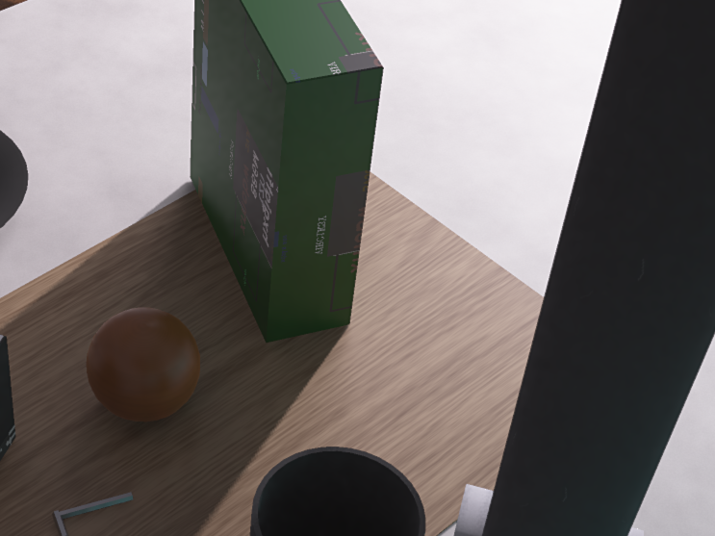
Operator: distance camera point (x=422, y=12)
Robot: 123.9 centimetres
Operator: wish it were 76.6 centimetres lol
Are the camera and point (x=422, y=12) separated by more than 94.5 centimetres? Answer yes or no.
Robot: Yes
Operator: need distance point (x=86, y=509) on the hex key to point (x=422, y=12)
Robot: 54.8 centimetres
